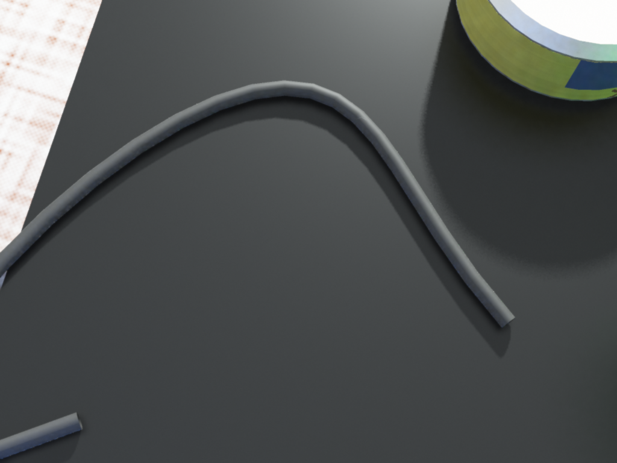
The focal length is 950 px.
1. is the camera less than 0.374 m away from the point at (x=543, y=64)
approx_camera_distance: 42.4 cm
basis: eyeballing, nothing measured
Yes.
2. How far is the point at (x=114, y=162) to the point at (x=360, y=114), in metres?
0.086 m.
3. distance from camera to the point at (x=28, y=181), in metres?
0.325 m.
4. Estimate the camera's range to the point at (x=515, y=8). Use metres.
0.317 m.
